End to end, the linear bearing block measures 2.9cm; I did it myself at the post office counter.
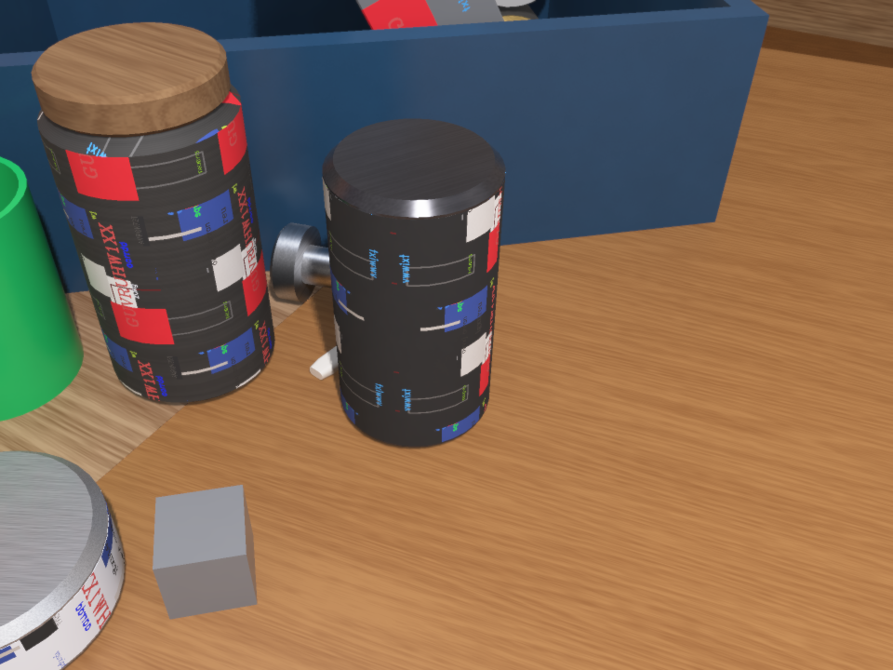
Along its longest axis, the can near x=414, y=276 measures 13cm.
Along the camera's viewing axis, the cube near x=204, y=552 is 29cm out.
